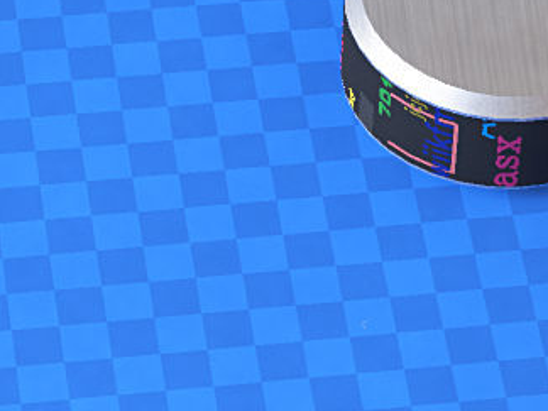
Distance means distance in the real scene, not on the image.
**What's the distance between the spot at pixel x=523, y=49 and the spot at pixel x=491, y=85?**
16mm

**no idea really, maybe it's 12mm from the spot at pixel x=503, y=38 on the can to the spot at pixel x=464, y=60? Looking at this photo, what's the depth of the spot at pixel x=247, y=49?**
1190mm

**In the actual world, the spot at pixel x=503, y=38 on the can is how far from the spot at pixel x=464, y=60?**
13mm

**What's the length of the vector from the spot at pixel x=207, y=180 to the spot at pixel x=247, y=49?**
49mm

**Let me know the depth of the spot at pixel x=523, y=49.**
1144mm

